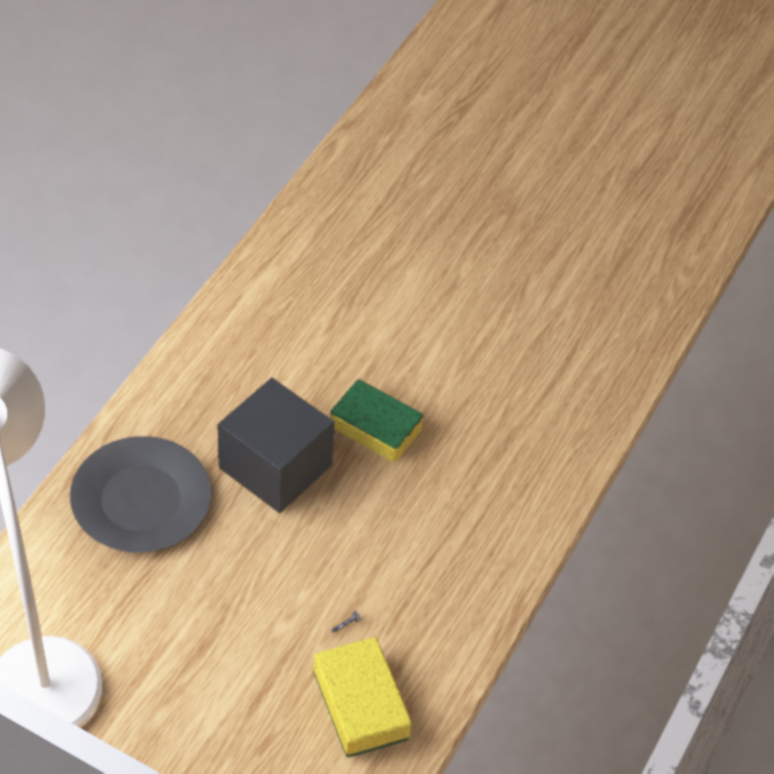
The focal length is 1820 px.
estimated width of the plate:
0.15 meters.
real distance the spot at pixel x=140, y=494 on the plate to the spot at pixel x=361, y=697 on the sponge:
0.36 meters.
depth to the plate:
2.02 meters.
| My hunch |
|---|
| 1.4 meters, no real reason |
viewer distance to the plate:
2.02 meters.
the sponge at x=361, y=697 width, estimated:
0.07 meters.
